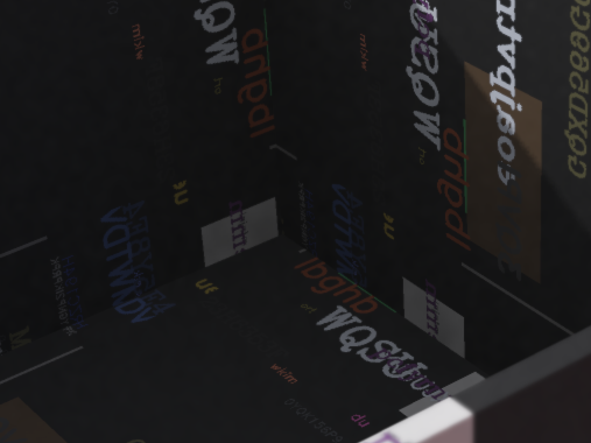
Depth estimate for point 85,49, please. 0.262 m
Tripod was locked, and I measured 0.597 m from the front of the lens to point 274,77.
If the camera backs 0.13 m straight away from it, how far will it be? 0.727 m
